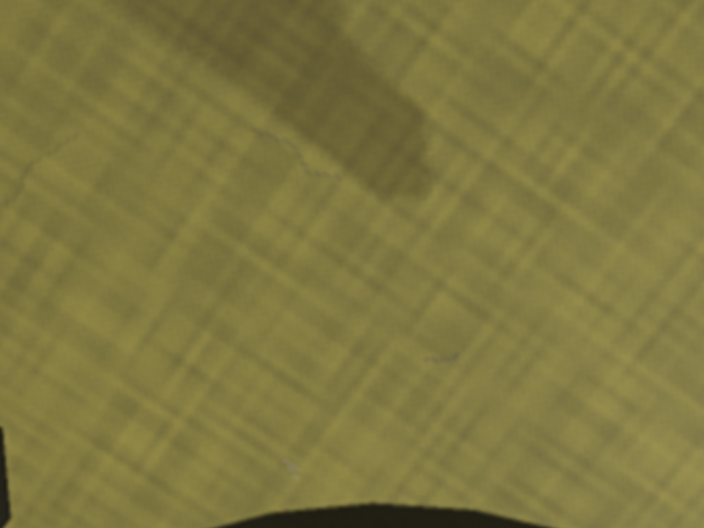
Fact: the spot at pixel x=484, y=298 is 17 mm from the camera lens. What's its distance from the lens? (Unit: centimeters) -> That 17 mm doesn't fit this picture. I'd estimate 16.8 cm.
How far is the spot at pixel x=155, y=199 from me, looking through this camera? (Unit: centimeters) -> 16.6 cm.
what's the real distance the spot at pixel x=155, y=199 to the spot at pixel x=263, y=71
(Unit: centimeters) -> 2.5 cm.
